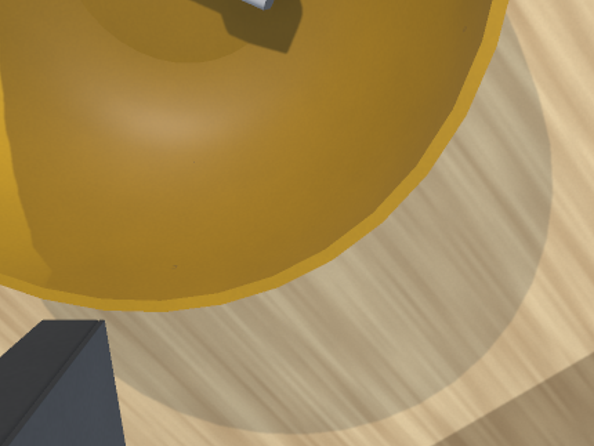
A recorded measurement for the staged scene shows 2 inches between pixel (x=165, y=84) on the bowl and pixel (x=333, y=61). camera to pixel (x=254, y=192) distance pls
Approx. 7 inches.
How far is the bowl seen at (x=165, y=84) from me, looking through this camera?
Approx. 8 inches.
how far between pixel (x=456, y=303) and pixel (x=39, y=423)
Approx. 6 inches.
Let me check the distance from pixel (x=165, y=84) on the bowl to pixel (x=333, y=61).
2 inches.
